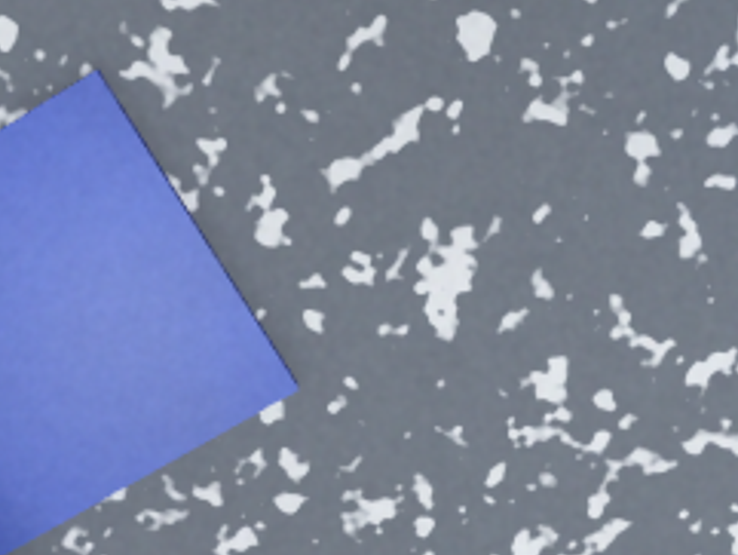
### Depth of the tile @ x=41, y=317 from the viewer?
23.9 centimeters.

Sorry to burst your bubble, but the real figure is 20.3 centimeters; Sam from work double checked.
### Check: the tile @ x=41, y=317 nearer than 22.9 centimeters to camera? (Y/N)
Y.

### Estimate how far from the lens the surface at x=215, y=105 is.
Depth: 19.9 centimeters.

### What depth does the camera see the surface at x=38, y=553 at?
That's 22 centimeters.

